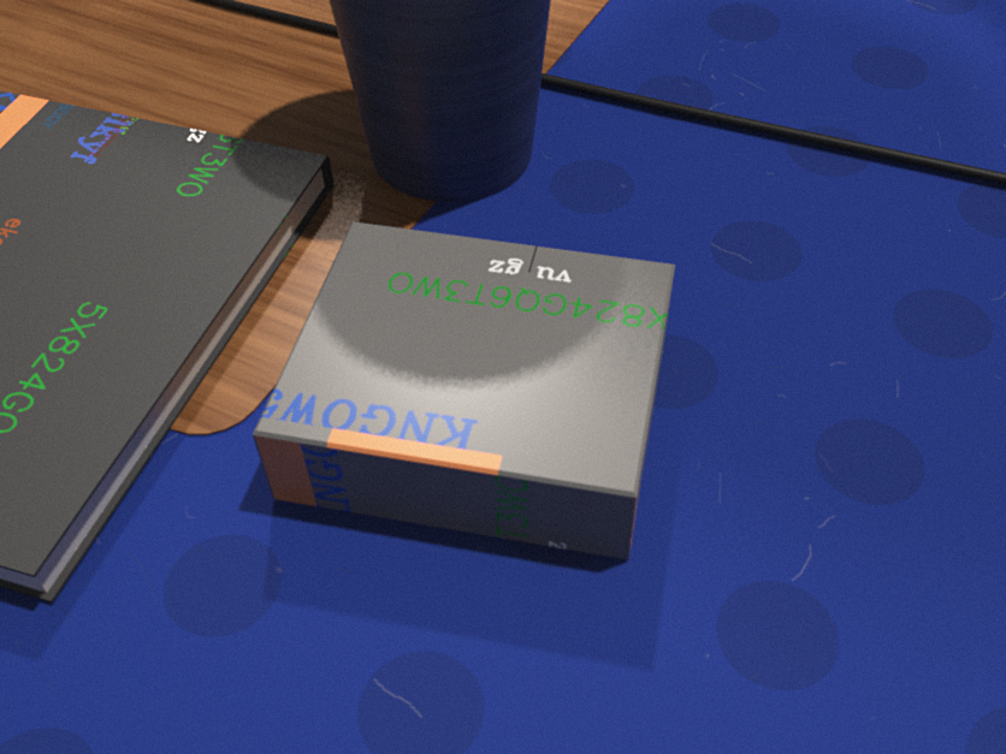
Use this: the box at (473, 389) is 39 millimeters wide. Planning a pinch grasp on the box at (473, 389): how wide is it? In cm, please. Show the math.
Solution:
Real span ≈ 3.9 cm, as given
There's nothing to calculate: the width is 3.9 cm.
